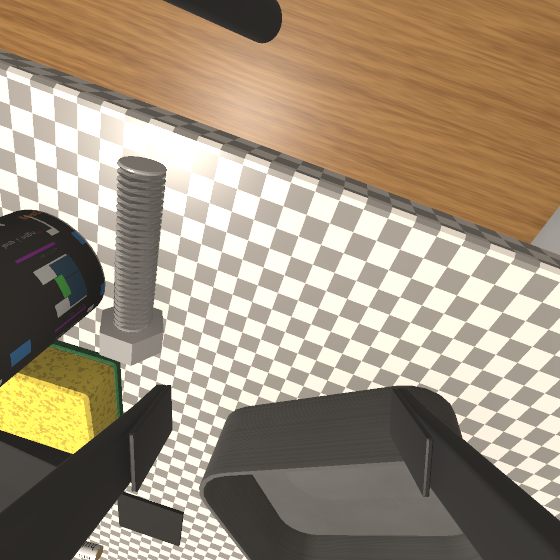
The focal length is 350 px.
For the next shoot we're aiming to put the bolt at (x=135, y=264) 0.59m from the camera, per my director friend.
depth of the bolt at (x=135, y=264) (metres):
0.16
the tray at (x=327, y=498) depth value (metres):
0.25
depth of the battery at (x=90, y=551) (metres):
0.38
